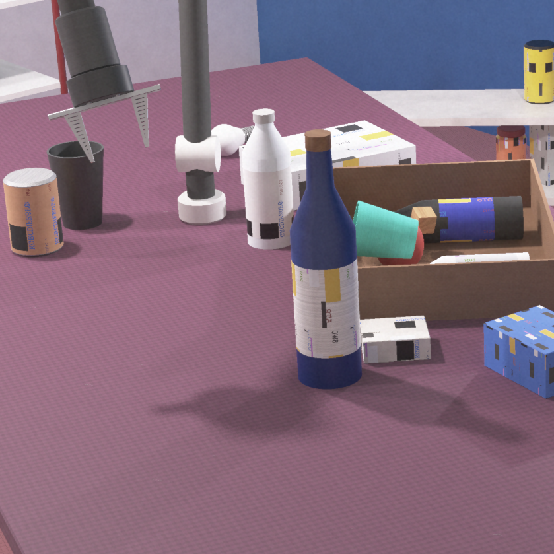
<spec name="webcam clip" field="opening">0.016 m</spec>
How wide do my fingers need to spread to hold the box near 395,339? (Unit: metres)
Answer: 0.08
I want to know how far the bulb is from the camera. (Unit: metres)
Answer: 2.96
